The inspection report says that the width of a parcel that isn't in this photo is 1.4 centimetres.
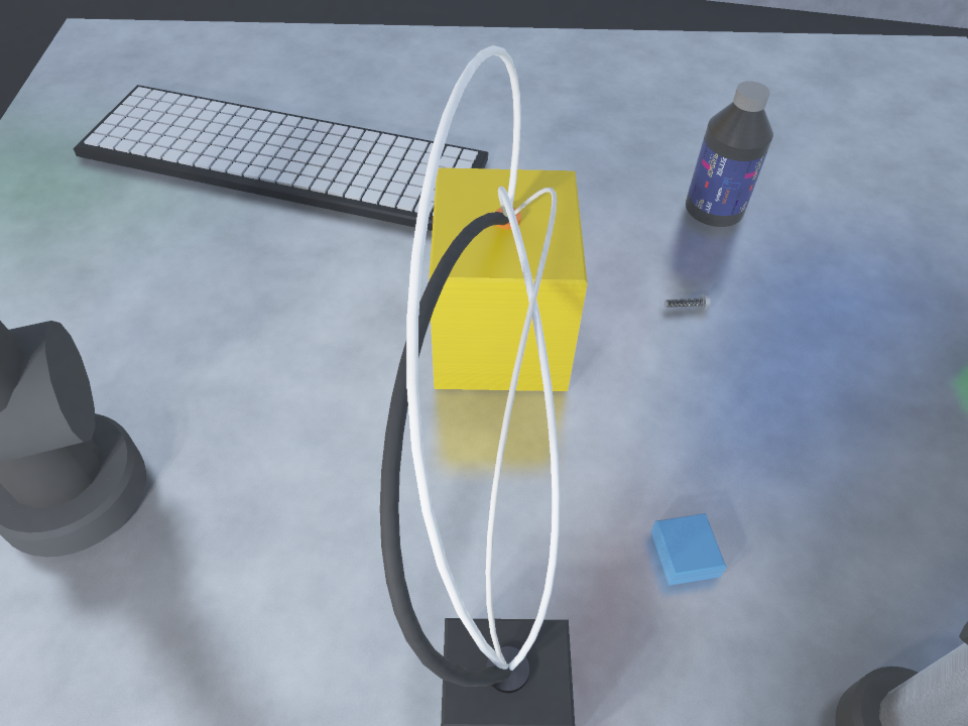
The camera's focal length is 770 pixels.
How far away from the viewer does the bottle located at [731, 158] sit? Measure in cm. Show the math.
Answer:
Physical size: about 6.1 cm
Opposite edges: (702, 143), (763, 163)
Size in the image = sqrt((763 - 702)^2 + (163 - 143)^2) = 64 px
Depth = focal length * physical size / size in the image = 770 * 6.1 / 64 = 73.4 cm
